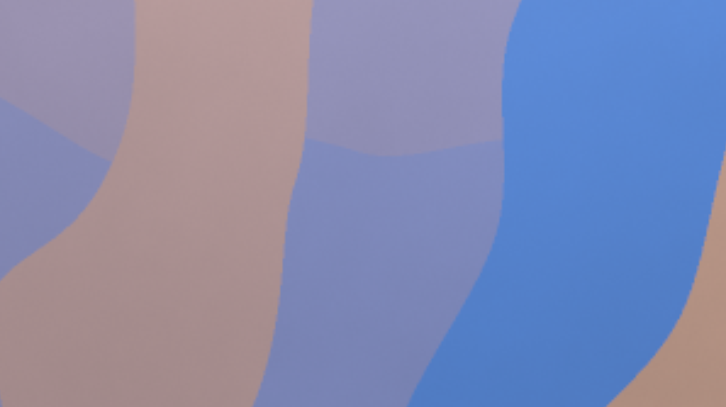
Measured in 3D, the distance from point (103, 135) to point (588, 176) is 4 inches.
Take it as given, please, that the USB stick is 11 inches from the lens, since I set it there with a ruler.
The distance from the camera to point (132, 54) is 8 inches.
